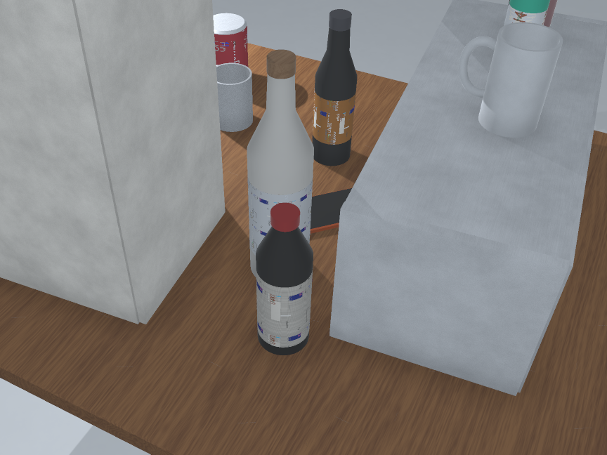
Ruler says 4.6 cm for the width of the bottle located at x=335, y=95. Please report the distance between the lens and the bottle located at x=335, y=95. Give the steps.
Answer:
True span ≈ 4.6 cm (given)
Opposite edges: (315, 85), (355, 89)
Apparent span = sqrt((355 - 315)^2 + (89 - 85)^2) = 40 px
Focal length ≈ 700 px
Depth = focal length * true span / apparent span = 700 * 4.6 / 40 = 80.5 cm
